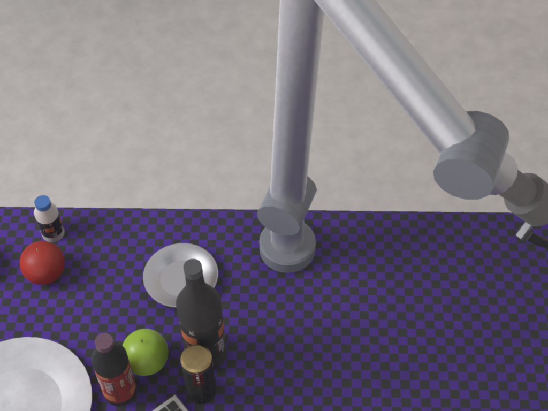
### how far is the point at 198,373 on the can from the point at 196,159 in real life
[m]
1.55 meters

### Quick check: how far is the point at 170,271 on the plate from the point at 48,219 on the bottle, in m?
0.26 meters

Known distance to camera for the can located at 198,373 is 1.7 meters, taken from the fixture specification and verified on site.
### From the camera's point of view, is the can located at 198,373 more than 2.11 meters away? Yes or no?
no

